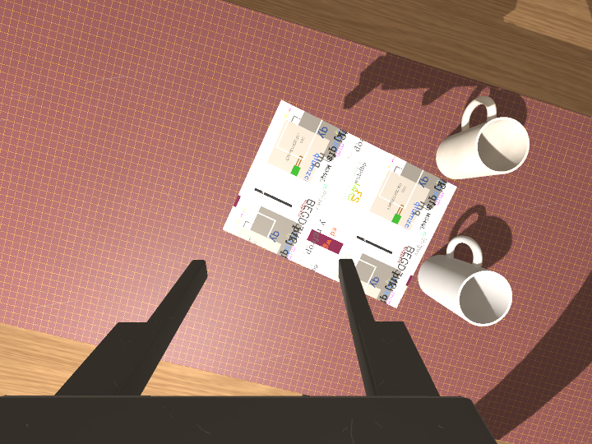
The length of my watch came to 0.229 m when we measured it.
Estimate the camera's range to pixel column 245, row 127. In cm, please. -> Approximately 41 centimetres.
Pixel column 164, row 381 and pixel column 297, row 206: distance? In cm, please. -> Approximately 109.2 centimetres.
